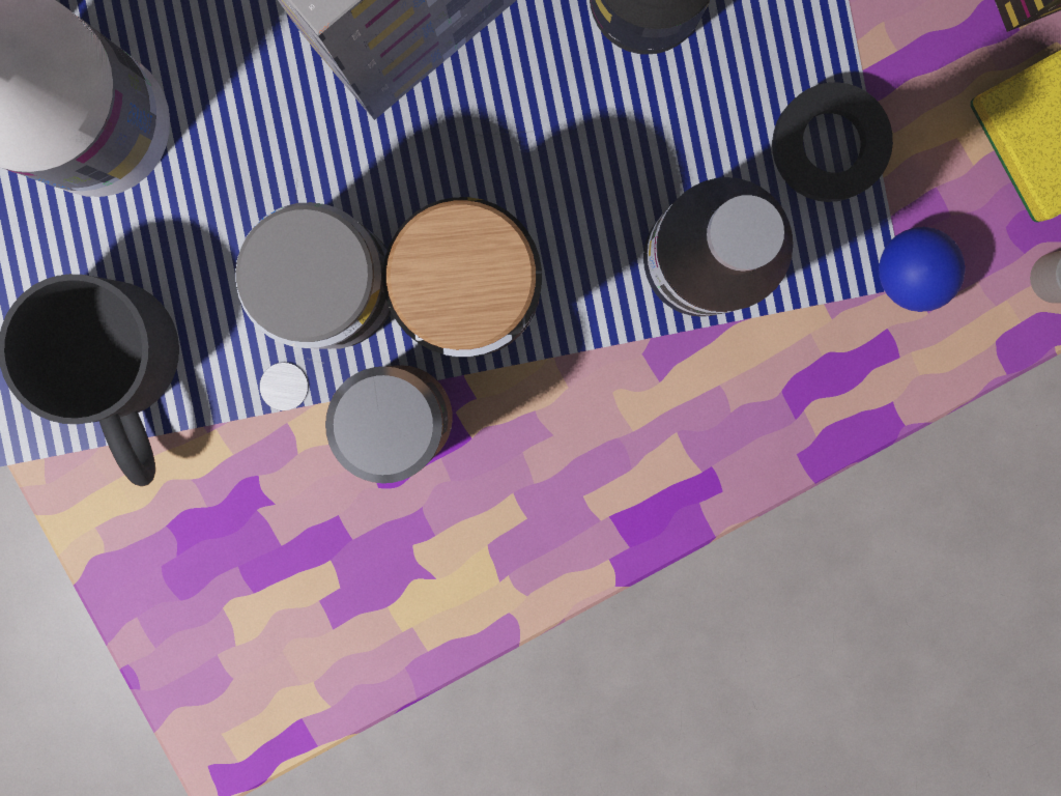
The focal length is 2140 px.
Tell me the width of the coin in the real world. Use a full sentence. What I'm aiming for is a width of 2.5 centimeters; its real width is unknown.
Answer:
Measured across, the coin comes to 2.4 centimeters.
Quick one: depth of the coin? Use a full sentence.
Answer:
Seen from the camera, the coin lies at a depth of 109.8 centimeters.
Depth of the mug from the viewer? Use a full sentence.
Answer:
The mug has a depth from the camera of 109.6 centimeters.
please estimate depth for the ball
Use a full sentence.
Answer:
The distance from the camera to the ball is 105.6 centimeters.
